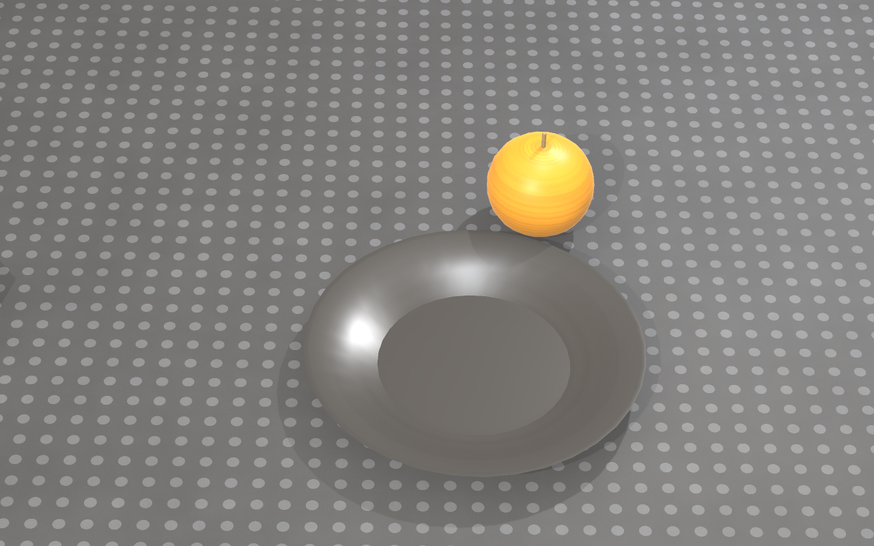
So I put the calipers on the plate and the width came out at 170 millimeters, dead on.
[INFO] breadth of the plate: 170 millimeters
